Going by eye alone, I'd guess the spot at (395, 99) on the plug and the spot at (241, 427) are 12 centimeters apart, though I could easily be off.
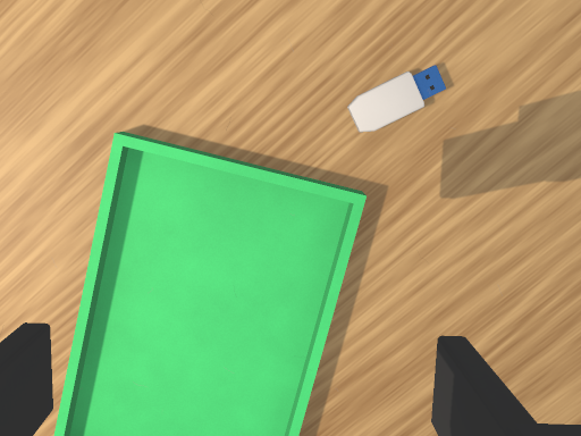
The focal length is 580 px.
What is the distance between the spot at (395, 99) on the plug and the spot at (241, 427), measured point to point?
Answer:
18.2 centimeters
